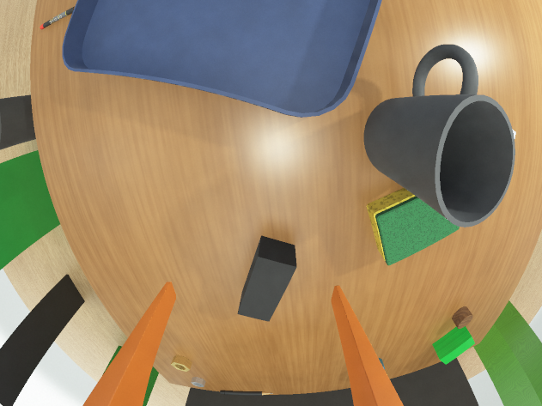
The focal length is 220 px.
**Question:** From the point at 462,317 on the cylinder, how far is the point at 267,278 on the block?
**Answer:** Somewhere around 338 millimetres.

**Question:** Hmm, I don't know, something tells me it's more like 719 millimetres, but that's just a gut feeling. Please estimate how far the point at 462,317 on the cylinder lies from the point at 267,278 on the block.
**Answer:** Straight line: 338 millimetres.

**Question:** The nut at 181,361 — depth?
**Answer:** Around 297 millimetres.

